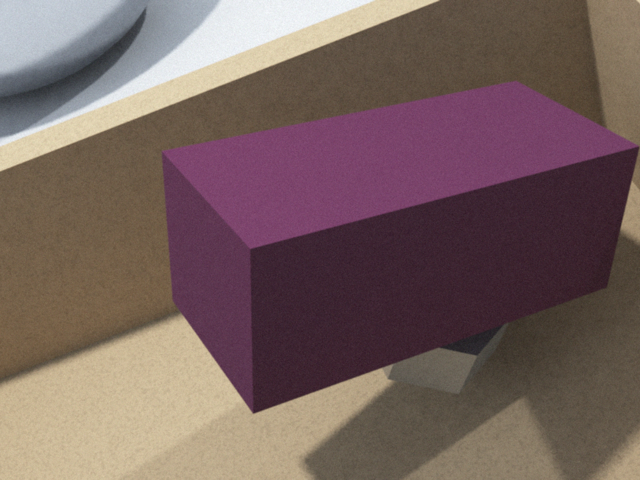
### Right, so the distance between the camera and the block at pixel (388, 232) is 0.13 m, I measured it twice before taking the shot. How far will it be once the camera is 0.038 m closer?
0.092 m

